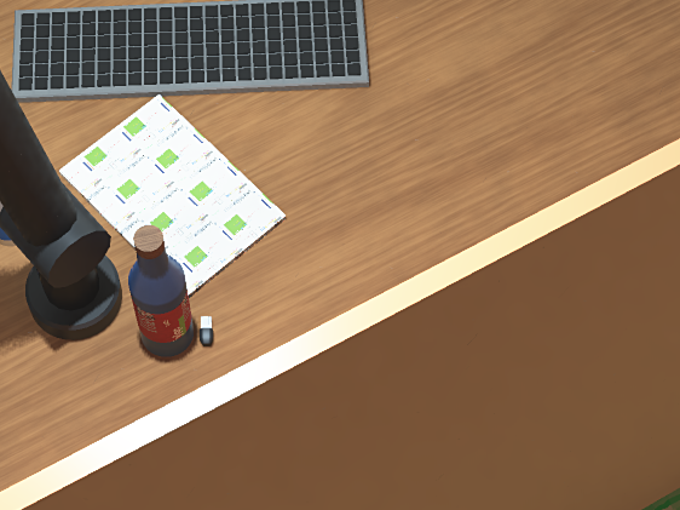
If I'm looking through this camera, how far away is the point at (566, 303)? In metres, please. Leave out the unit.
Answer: 1.44
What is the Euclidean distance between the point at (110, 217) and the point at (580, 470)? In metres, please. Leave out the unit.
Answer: 0.74
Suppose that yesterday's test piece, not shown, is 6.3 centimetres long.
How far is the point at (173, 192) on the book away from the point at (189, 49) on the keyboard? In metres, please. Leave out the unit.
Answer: 0.2
